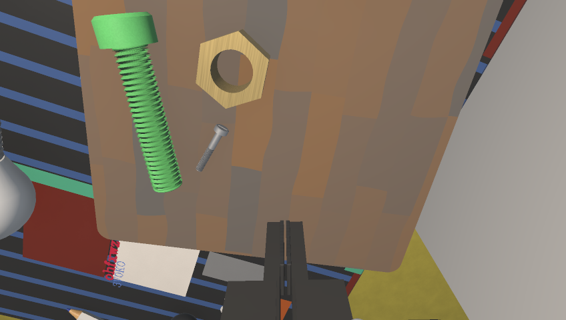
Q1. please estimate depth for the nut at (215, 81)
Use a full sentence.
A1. Seen from the camera, the nut at (215, 81) lies at a depth of 19.3 cm.

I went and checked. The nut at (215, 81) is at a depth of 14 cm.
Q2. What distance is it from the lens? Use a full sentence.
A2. The camera is separated from the nut at (215, 81) by 14 cm.

